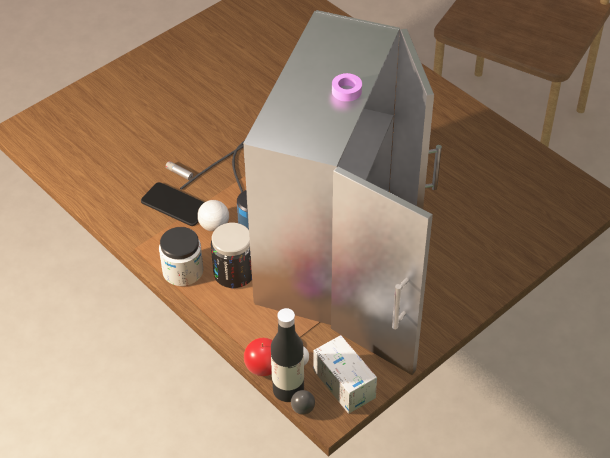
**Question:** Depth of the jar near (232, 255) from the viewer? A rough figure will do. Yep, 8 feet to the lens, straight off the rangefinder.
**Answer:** 8 feet

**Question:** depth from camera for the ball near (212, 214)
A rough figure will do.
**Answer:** about 8 feet

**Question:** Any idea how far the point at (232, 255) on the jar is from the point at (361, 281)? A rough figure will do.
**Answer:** about 1 foot

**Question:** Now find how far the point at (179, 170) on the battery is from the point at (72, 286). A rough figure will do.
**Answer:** about 4 feet

